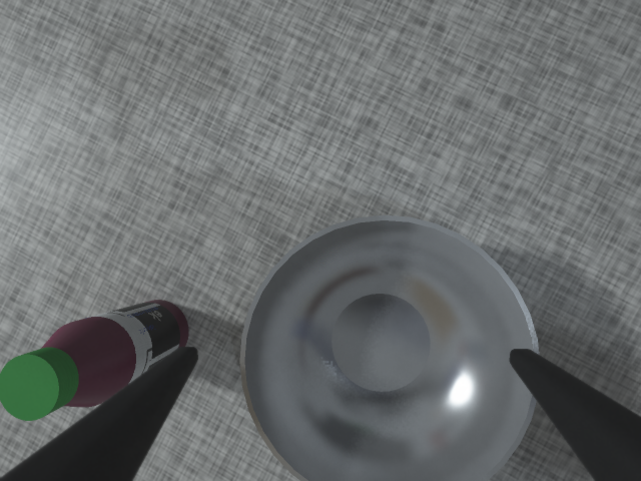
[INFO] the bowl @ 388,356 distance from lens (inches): 11.2
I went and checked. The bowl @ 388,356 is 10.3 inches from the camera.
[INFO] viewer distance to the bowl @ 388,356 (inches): 10.3
